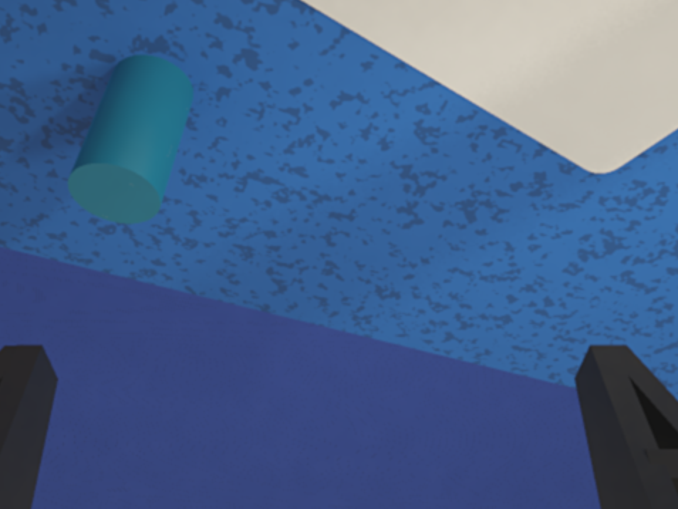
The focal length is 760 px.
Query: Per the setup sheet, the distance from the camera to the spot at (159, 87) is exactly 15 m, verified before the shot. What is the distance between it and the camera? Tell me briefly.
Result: About 15 inches, going by the photo. Is 15 m a typo?
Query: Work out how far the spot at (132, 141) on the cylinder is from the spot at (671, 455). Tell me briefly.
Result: My estimate is 12.2 inches.
